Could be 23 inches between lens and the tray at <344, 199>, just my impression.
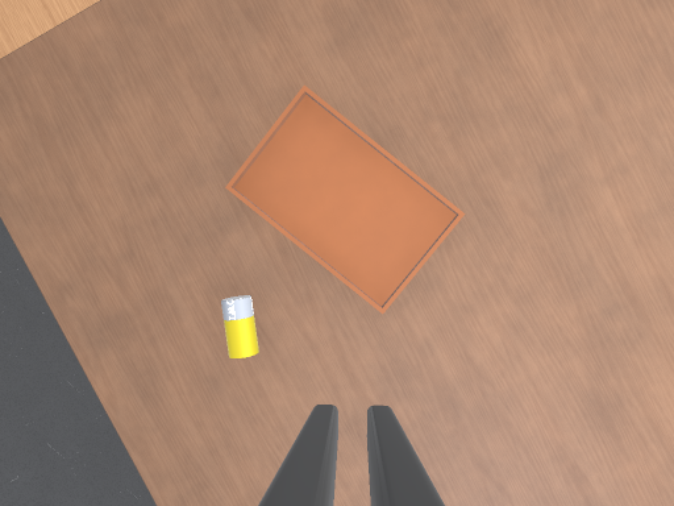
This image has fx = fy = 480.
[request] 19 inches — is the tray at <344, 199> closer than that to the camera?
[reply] Yes
